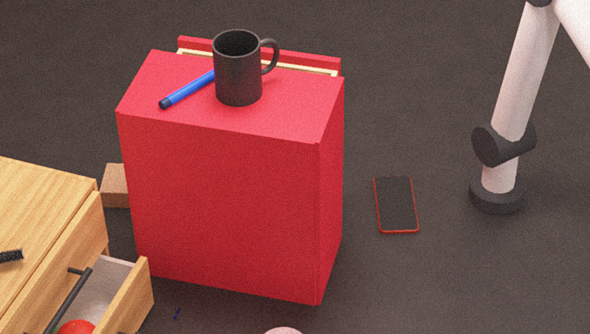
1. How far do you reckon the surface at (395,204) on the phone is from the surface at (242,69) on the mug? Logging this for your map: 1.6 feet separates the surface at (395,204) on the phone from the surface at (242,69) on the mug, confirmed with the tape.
The answer is 1.6 feet.
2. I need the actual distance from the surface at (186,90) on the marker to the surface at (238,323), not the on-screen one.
1.3 feet
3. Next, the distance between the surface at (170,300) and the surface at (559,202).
Straight line: 2.3 feet.
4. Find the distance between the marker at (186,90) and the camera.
The camera is 5.5 feet from the marker at (186,90).
